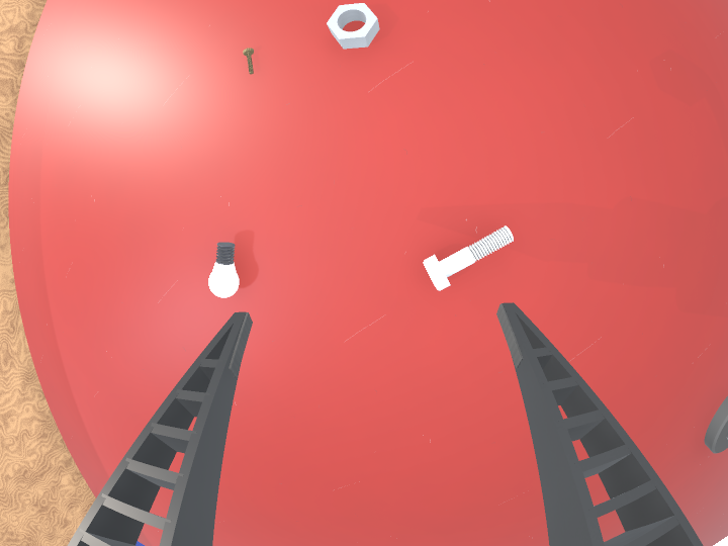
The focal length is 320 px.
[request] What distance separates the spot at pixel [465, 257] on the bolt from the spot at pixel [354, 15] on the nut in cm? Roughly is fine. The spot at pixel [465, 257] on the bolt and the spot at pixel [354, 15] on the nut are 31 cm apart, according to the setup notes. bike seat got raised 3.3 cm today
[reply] 31 cm
